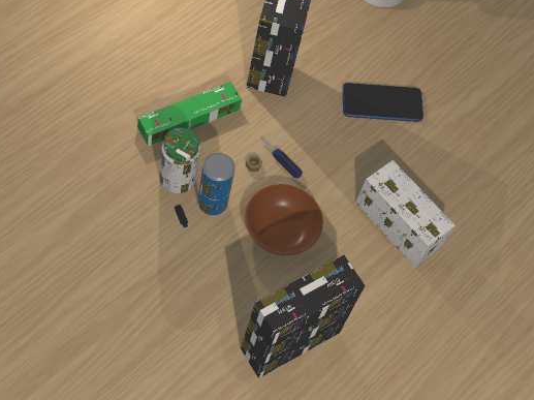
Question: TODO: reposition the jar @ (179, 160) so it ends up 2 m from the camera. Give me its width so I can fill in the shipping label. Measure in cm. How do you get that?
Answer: Distance ~ 174.8 cm
Opposite edges: (161, 158), (198, 163)
Apparent size = sqrt((198 - 161)**2 + (163 - 158)**2) = 37 px
Focal length ~ 1050 px
Physical size = distance * apparent size / focal length = 174.8 * 37 / 1050 = 6.2 cm
